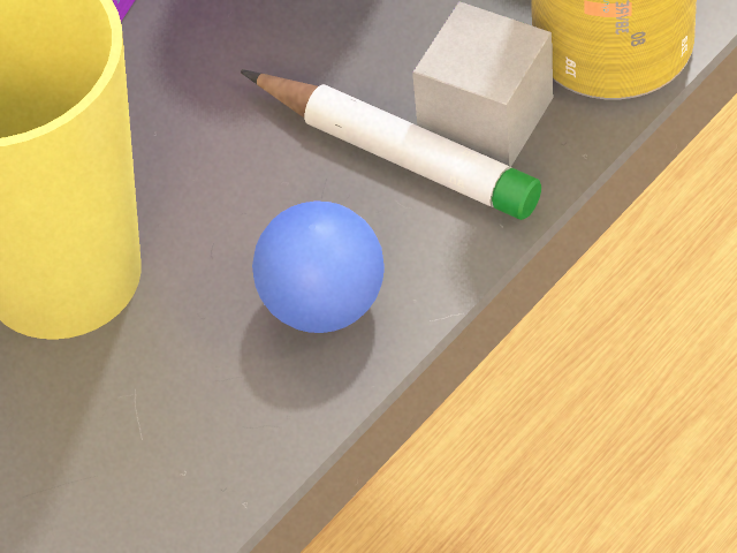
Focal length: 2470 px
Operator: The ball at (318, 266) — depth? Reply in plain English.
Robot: The ball at (318, 266) sits 0.73 m from the camera.
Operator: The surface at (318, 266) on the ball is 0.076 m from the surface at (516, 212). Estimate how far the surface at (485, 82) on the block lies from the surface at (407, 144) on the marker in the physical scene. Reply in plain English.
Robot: The vector from the surface at (407, 144) on the marker to the surface at (485, 82) on the block has a length of 0.033 m.
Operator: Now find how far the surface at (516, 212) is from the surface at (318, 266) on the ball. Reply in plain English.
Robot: The surface at (318, 266) on the ball and the surface at (516, 212) are 0.076 m apart.
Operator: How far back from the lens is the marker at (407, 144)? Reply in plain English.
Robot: Seen from the camera, the marker at (407, 144) lies at a depth of 0.787 m.
